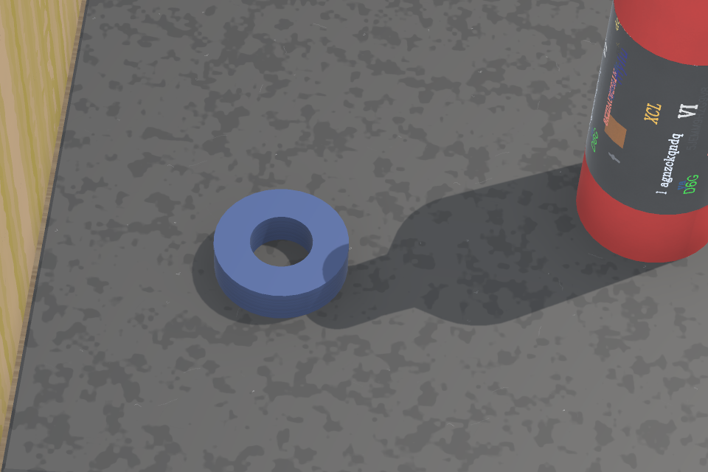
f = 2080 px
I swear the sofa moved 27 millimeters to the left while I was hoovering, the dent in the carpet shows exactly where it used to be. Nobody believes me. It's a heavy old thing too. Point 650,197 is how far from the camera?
About 1037 millimeters
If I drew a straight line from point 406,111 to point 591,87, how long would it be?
About 105 millimeters
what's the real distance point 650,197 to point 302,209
About 177 millimeters
